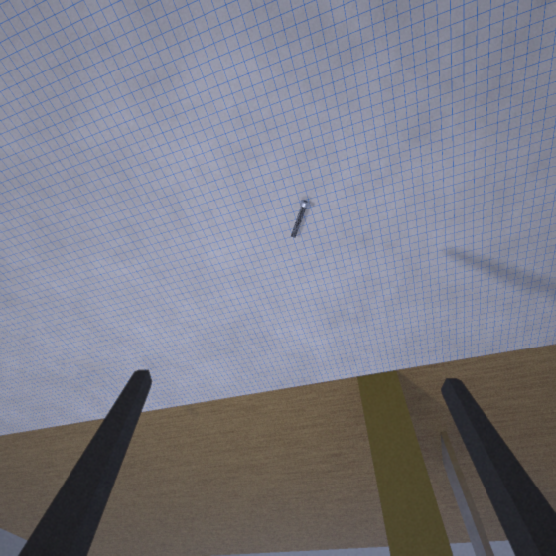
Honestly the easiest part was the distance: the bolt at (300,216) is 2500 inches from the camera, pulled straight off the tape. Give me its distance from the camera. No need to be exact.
It looks closer to 13 inches, so I'd double-check that 2500 inches.
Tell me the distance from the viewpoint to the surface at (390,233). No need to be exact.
~14 inches
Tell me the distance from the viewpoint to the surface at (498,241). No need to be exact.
~14 inches
